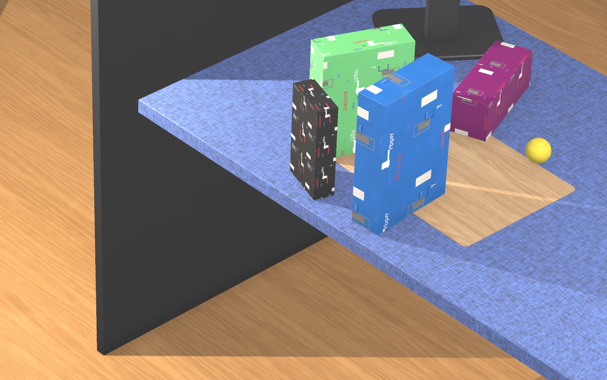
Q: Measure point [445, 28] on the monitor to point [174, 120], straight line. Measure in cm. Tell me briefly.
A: 54 cm
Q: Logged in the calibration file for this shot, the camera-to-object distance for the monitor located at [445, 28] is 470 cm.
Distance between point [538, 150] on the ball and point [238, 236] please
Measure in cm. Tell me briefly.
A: I get 90 cm.
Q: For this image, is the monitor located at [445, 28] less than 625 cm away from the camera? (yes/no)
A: Yes.
